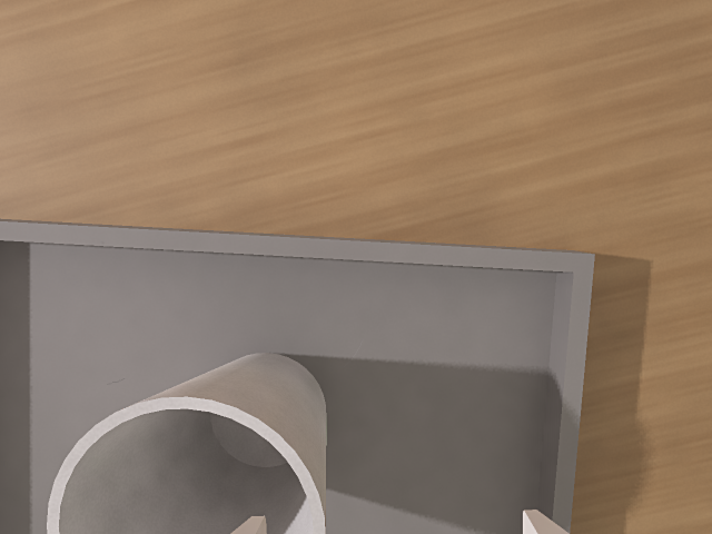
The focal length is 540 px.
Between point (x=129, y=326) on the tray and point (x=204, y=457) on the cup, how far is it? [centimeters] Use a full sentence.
The segment joining point (x=204, y=457) on the cup and point (x=129, y=326) on the tray has a length of 6 cm.
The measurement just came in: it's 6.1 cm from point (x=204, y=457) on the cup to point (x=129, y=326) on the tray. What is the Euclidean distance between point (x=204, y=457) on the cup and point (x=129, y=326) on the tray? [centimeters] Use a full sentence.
Between point (x=204, y=457) on the cup and point (x=129, y=326) on the tray, the distance is 6.1 cm.
